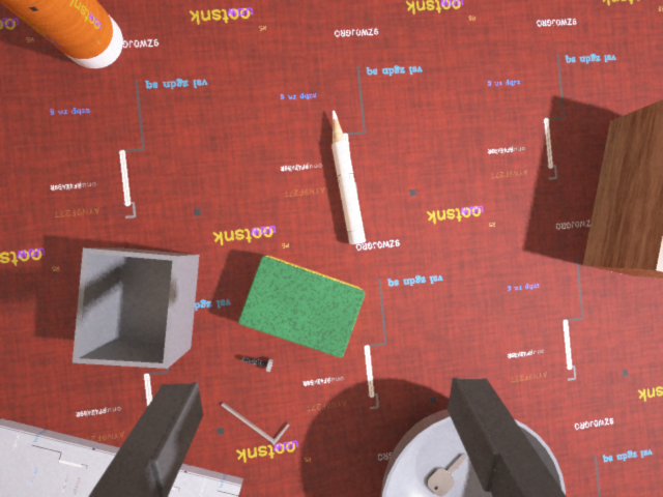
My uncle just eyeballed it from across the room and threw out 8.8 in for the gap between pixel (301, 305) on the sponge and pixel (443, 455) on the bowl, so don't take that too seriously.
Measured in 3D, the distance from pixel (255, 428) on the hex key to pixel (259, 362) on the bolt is 2.6 in.
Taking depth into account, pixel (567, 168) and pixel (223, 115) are 14.5 in apart.
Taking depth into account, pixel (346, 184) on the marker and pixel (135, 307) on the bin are 9.3 in apart.
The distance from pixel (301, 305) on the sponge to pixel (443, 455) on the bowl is 8.7 in.
